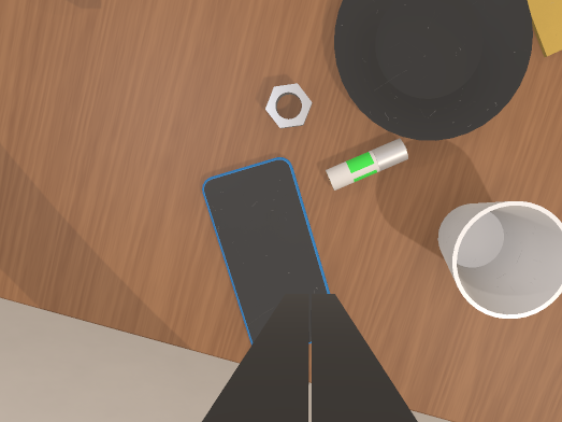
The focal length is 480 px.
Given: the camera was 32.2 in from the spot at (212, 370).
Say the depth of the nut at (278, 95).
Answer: 14.7 in
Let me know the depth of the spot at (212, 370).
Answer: 32.2 in
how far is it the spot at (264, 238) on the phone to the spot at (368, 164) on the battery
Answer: 4.1 in
